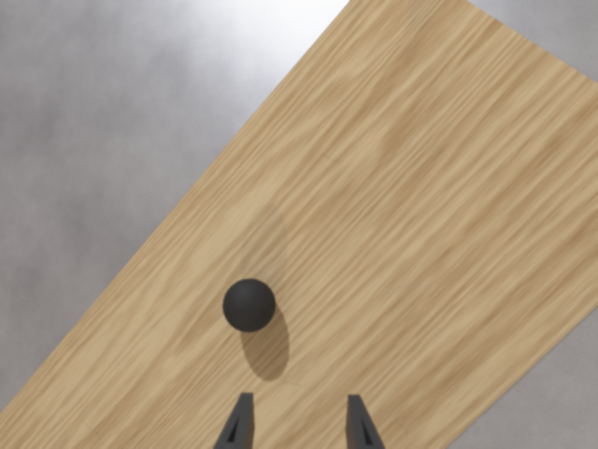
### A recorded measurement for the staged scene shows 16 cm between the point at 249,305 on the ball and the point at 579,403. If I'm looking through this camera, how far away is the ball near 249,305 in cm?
Approximately 19.1 cm

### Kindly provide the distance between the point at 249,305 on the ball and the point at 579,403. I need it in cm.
16 cm

